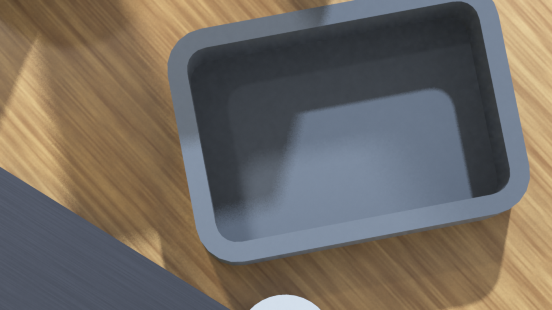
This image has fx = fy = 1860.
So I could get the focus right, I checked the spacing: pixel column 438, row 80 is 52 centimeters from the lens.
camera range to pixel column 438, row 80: 52 centimeters
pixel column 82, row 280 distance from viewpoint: 30.4 centimeters
